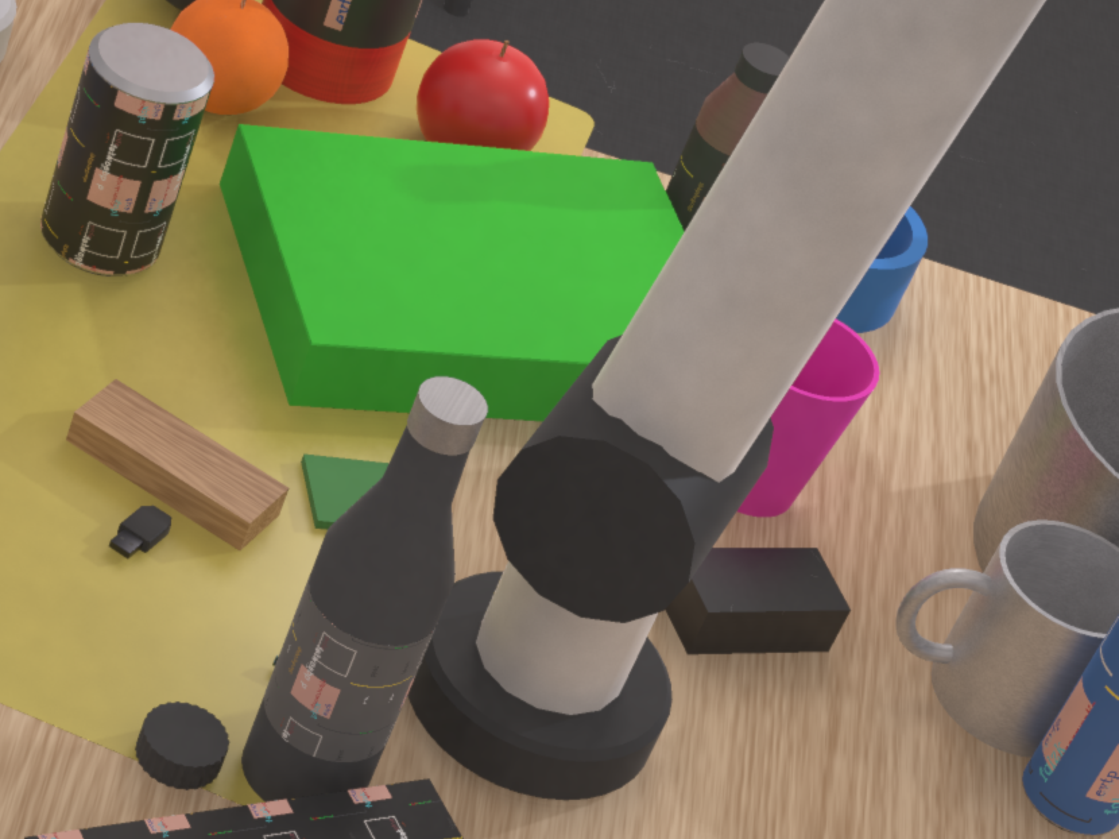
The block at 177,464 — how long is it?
It's 11 cm long.
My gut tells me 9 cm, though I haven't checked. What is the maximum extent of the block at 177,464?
Probably 11 cm.
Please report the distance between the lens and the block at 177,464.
It's 166 cm away.
